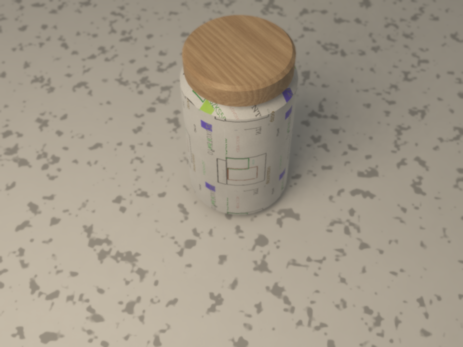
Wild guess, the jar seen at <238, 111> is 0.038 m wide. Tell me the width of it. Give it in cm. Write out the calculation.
Depth ~ 32.6 cm
Edge pixels: (183, 114), (293, 114)
Span in the image = 293 - 183 = 110 px
Focal length ~ 570 px
Physical span = depth * span in the image / focal length = 32.6 * 110 / 570 = 6.3 cm
